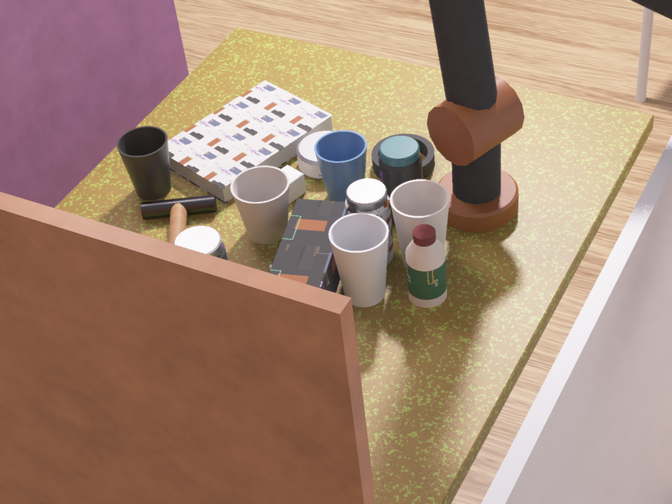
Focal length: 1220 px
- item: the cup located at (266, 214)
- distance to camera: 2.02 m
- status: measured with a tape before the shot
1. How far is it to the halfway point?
It works out to 1.01 m.
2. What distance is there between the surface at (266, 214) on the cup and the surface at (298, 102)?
It comes to 0.37 m.
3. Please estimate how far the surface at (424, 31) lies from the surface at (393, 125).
2.13 m
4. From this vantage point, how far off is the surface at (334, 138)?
The camera is 2.12 m from the surface at (334, 138).
